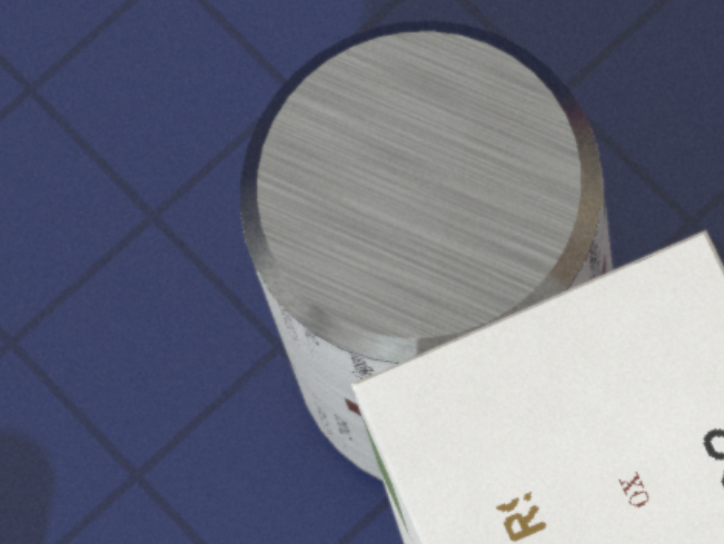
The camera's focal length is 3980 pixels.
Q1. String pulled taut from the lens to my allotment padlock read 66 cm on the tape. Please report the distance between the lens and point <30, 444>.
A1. 91.2 cm

